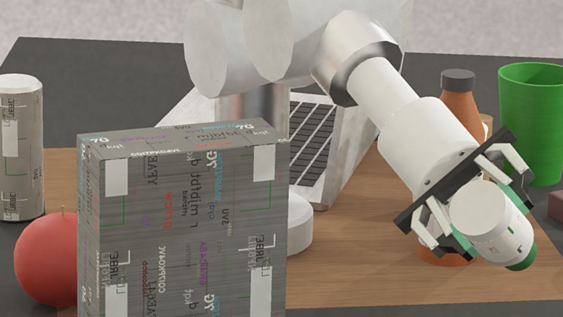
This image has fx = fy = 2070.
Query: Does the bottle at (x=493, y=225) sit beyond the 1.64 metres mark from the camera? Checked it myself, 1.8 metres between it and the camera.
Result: Yes
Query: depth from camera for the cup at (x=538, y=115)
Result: About 2.47 metres
